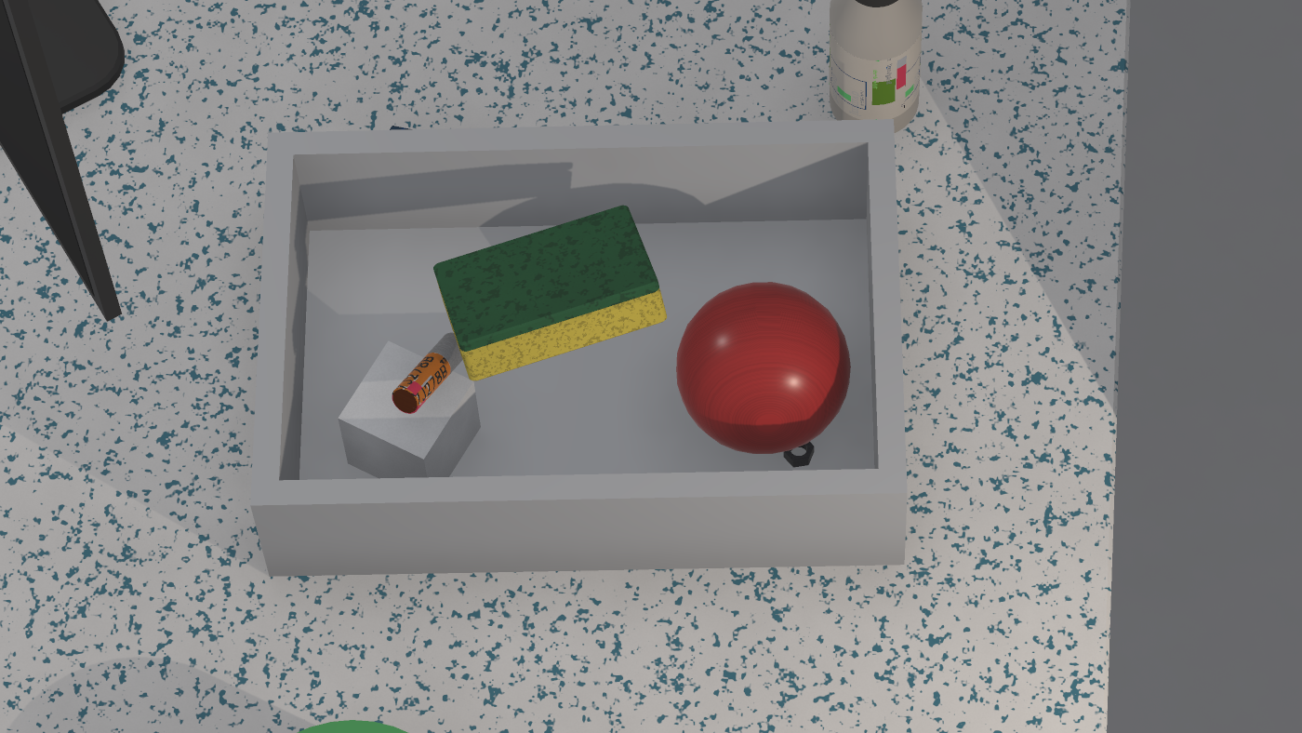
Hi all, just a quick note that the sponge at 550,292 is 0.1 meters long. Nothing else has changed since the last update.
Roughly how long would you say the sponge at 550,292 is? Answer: 0.1 meters
